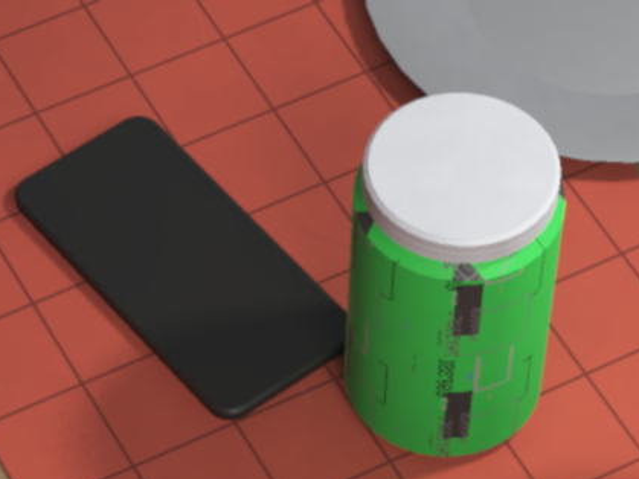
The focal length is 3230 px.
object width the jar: 8cm.
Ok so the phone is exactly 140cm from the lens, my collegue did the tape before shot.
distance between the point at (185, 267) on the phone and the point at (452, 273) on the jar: 19cm.
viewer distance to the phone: 140cm.
